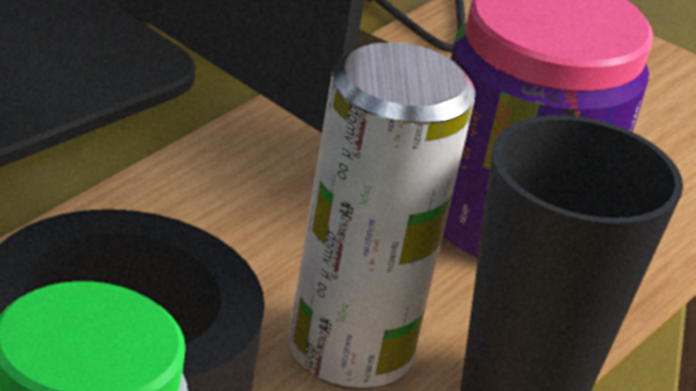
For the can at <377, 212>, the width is 5.2 cm.
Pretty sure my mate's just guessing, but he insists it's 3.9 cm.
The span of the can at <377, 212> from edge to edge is 5.2 cm.
